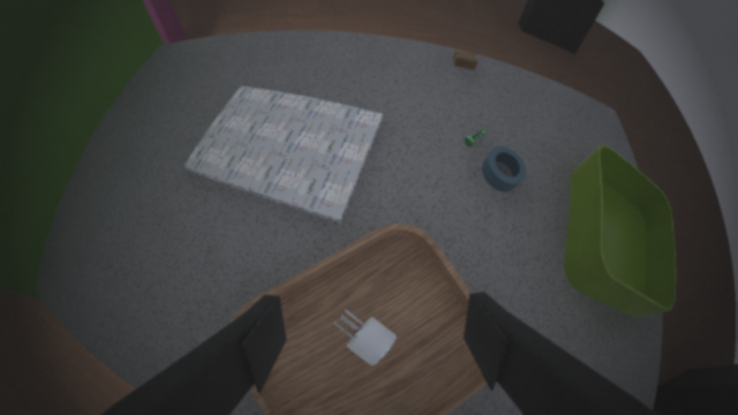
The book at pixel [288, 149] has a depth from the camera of 26.9cm.
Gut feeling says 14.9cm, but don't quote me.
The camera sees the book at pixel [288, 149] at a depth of 26.9cm.
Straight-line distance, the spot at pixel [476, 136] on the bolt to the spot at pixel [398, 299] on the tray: 20.2cm.
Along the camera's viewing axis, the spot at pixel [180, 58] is 36.6cm out.
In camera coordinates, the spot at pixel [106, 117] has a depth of 31.1cm.
